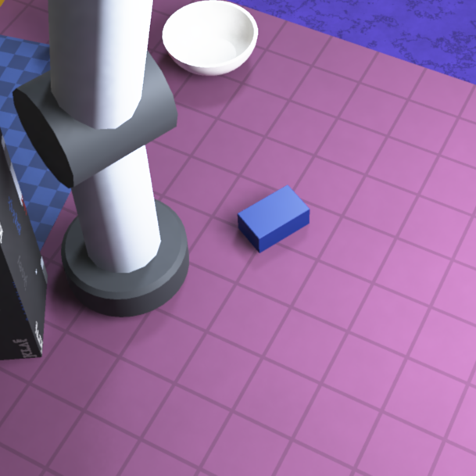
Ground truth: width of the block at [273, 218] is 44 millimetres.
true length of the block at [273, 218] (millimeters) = 67
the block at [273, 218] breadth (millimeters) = 44
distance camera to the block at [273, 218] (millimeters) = 1050
